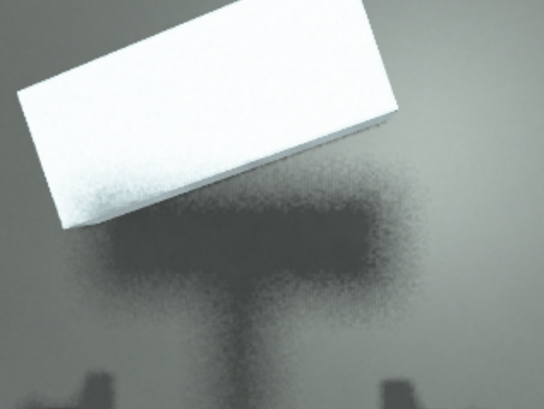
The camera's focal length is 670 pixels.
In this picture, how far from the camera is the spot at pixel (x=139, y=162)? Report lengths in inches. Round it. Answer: 7
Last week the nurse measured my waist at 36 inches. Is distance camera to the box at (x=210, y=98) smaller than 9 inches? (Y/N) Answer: Y
